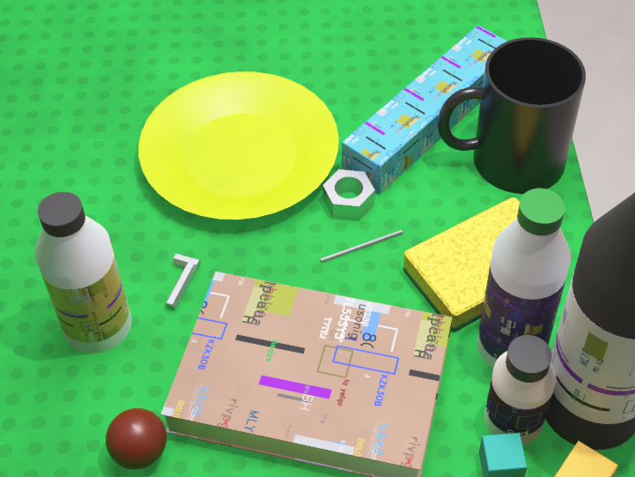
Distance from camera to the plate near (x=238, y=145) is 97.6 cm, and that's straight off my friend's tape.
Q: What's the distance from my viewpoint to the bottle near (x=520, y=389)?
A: The bottle near (x=520, y=389) has a depth from the camera of 74.2 cm.
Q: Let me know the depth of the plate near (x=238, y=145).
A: The plate near (x=238, y=145) sits 97.6 cm from the camera.
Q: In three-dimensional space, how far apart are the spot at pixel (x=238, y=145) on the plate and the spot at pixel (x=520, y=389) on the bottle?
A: The direct distance between the spot at pixel (x=238, y=145) on the plate and the spot at pixel (x=520, y=389) on the bottle works out to 36.5 cm.
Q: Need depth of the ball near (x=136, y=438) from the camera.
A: The ball near (x=136, y=438) is at a depth of 76.3 cm.
